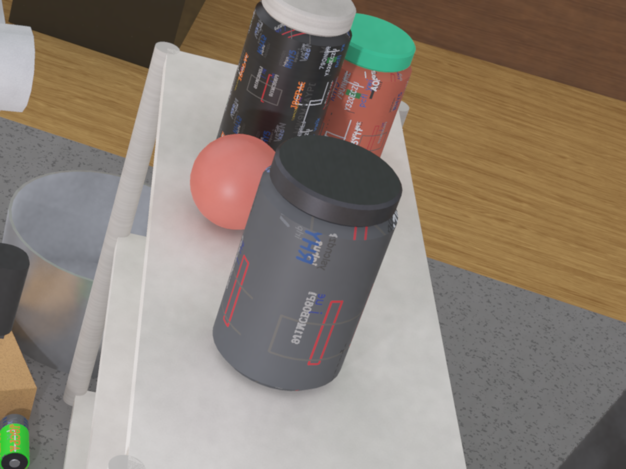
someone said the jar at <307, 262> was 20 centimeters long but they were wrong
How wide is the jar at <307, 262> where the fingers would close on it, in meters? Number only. 0.08
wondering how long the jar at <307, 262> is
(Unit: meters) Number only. 0.151
